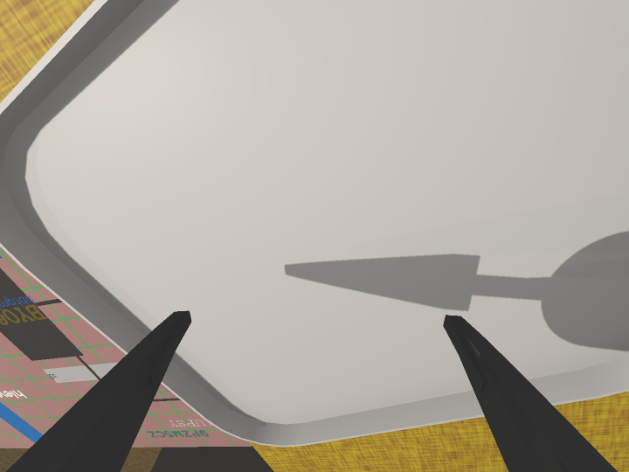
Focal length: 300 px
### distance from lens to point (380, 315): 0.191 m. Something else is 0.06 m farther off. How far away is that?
0.251 m.

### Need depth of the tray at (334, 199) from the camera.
0.155 m.

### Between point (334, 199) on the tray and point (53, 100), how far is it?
0.143 m.

